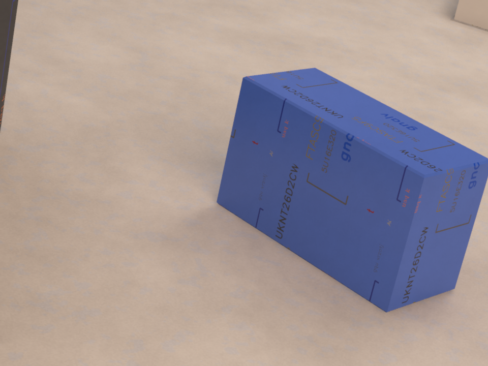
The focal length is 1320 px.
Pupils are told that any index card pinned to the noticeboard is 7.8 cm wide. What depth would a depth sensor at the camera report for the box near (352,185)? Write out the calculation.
Real size ≈ 10.1 cm
Edges: (232, 128), (465, 250)
Size in the image = √((465 − 232)² + (250 − 128)²) = 263 px
Distance from the camera = focal length × real size ÷ size in the image = 1320 × 10.1 ÷ 263 = 50.7 cm
